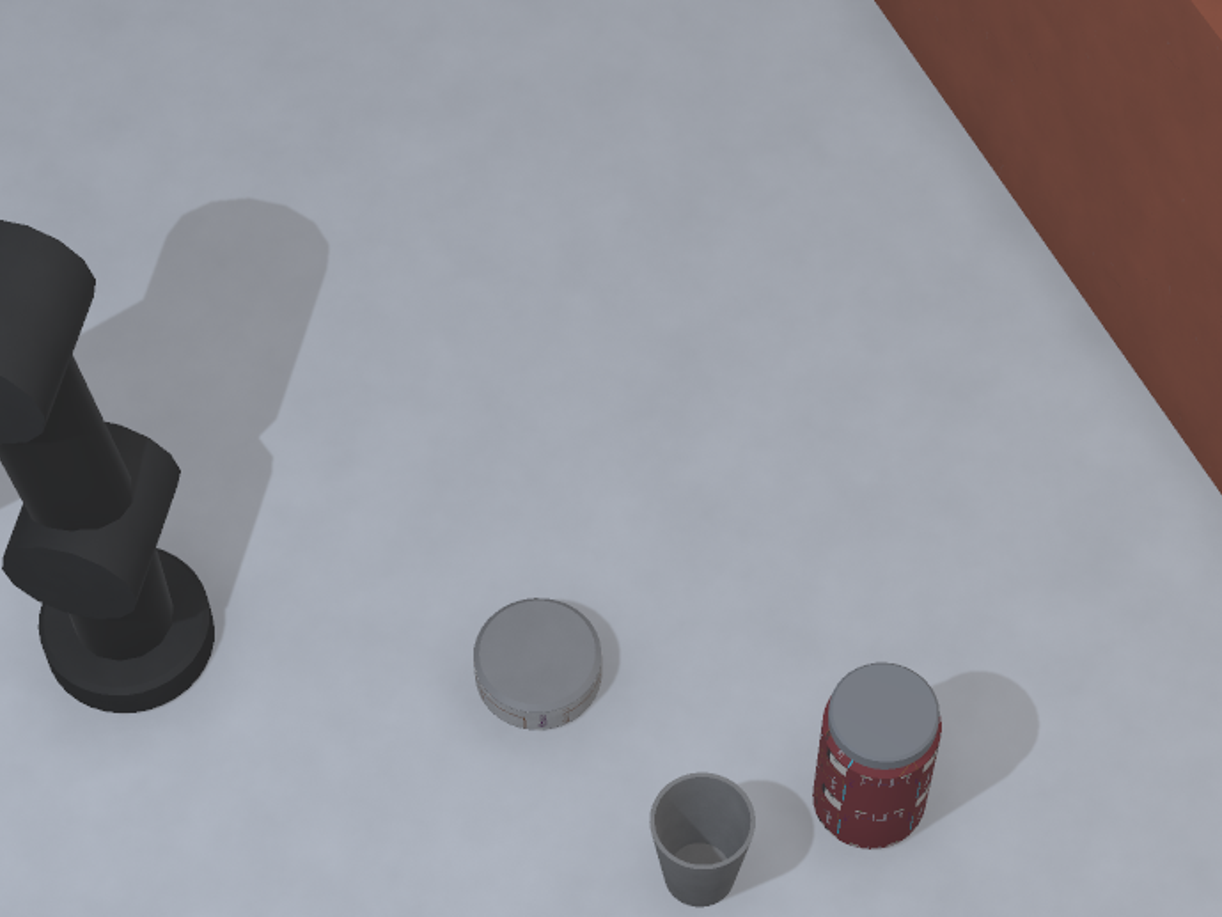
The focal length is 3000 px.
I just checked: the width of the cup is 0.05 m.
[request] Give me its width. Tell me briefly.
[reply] 0.05 m wide.
